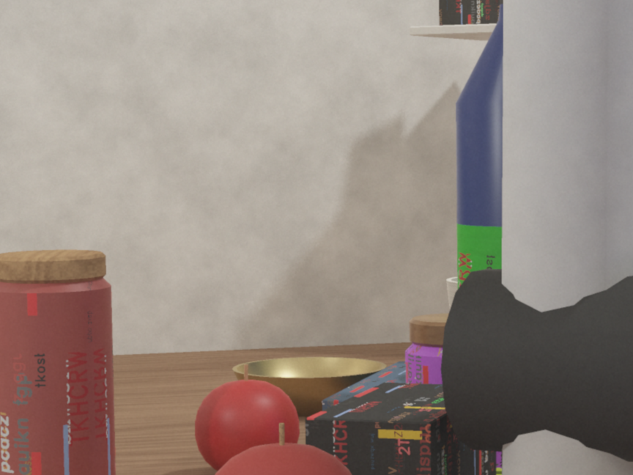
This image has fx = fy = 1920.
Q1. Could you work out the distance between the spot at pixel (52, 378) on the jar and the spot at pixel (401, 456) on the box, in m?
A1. 0.249 m

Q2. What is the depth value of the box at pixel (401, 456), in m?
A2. 0.965 m

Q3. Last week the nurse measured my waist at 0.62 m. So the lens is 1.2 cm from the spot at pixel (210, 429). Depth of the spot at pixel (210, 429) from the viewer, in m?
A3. 1.2 cm can't be right. It looks like about 1.187 m.

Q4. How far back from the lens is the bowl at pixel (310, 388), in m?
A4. 1.414 m

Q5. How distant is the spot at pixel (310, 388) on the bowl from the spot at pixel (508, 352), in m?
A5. 0.509 m

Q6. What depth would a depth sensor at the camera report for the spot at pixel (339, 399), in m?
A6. 1.285 m

